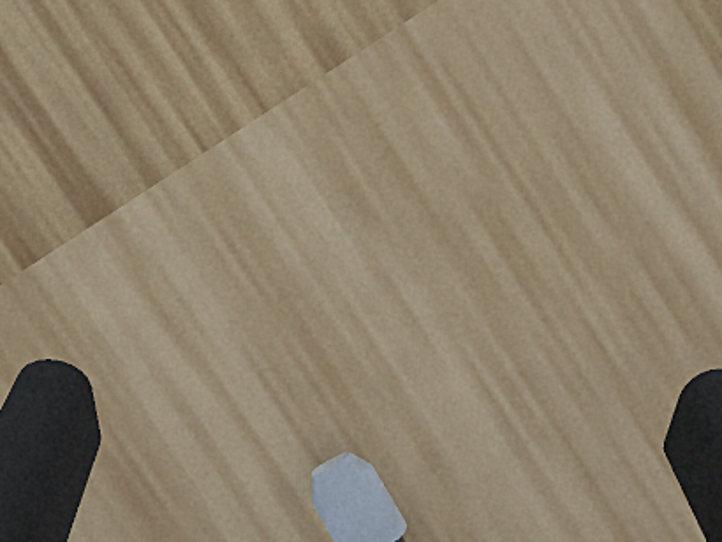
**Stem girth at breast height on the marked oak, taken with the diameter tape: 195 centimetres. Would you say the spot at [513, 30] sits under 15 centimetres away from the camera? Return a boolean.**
False

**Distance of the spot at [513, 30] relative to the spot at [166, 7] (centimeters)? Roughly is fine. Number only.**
8

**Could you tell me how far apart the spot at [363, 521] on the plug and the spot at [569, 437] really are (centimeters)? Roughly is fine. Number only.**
6

